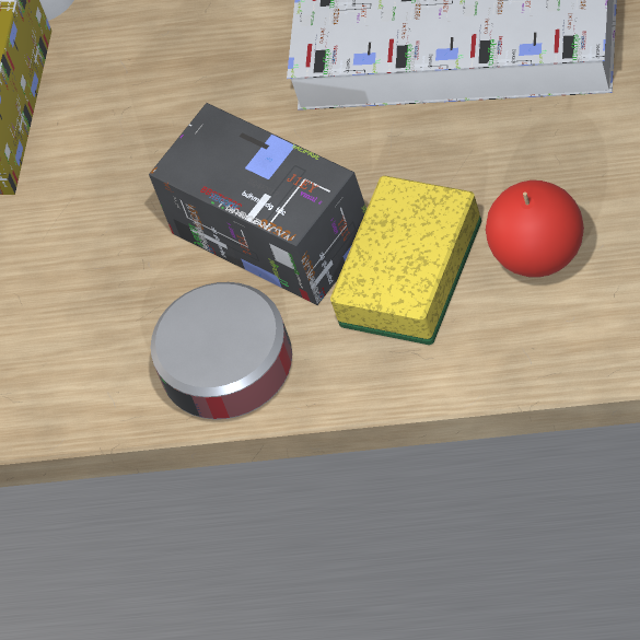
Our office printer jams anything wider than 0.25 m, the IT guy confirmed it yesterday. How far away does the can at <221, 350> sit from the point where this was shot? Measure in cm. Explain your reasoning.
Real span ≈ 8.4 cm
Endpoints: (157, 374), (284, 327)
Span in the image = √((284 − 157)² + (374 − 327)²) = 135 px
Focal length ≈ 4170 px
Distance from the camera = focal length × real span / span in the image = 4170 × 8.4 / 135 = 259.5 cm
